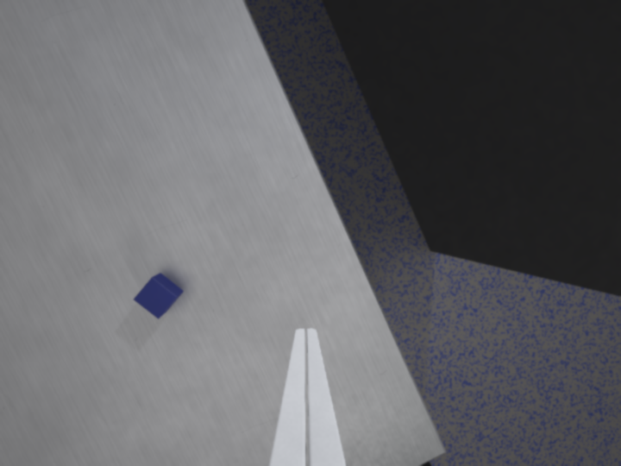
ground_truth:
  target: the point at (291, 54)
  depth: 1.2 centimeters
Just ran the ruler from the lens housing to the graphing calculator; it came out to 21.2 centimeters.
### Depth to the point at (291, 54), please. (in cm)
It looks closer to 121.6 centimeters, so I'd double-check that 1.2 centimeters.

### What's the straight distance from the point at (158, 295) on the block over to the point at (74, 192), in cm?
Approx. 12.4 centimeters.

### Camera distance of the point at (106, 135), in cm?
Approx. 37.3 centimeters.

